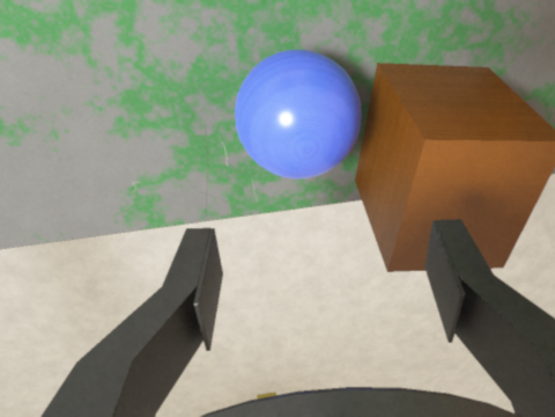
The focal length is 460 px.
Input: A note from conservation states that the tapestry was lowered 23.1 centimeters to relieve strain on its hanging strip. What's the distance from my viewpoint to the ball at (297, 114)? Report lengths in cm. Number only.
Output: 18.2
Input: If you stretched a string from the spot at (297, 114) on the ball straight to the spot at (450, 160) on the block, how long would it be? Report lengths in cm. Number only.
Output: 6.2
